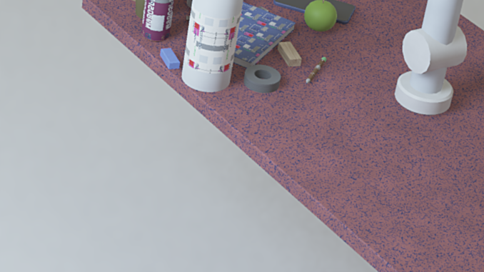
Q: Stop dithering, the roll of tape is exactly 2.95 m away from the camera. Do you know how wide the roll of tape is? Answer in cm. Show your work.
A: Distance ≈ 295.0 cm (as stated)
Opposite edges: (244, 75), (279, 82)
Apparent span = sqrt((279 - 244)^2 + (82 - 75)^2) = 36 px
Focal length ≈ 1620 px
Actual span = distance * apparent span / focal length = 295.0 * 36 / 1620 = 6.6 cm
